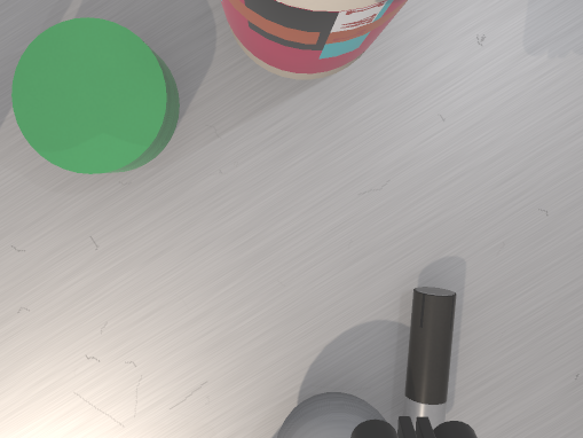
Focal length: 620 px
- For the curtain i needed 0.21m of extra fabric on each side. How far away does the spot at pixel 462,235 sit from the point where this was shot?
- roughly 0.218m
